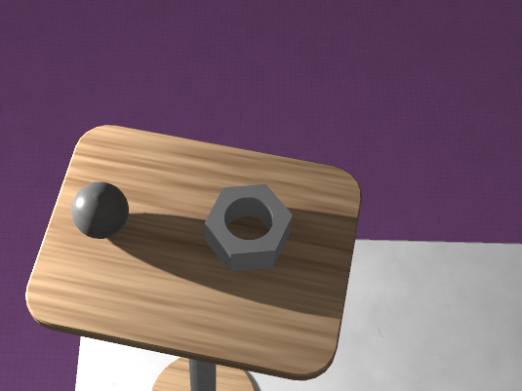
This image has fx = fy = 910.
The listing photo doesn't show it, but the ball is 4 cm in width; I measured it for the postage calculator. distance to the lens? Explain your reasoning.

Physical size ≈ 4.0 cm (from the question)
Edge pixels: (71, 210), (128, 210)
Size in pixels = 128 - 71 = 57 px
Distance from the camera = focal length × physical size / size in pixels = 910 × 4.0 / 57 = 63.9 cm
